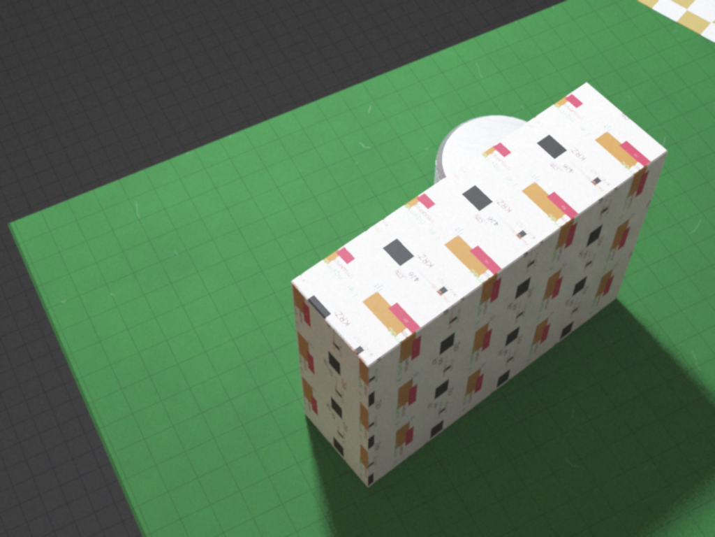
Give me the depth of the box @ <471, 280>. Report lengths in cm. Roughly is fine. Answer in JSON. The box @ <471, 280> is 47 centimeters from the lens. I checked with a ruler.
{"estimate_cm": 47}
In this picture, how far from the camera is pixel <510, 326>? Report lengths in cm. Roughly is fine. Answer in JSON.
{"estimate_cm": 53}
